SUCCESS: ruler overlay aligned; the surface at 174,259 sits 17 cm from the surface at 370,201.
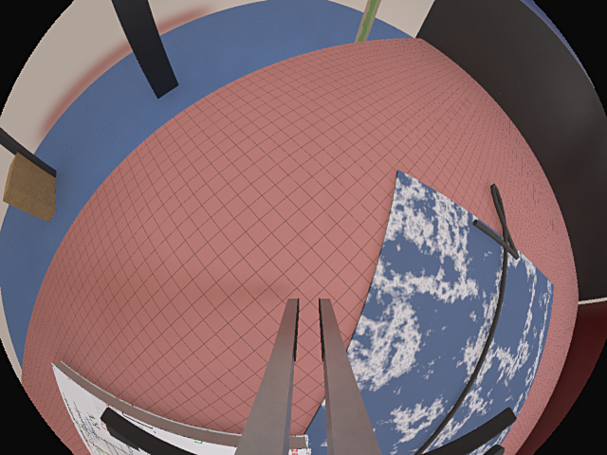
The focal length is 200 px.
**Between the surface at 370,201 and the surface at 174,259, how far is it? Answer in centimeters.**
17 cm

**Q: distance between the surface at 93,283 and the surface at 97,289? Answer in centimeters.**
0.9 cm

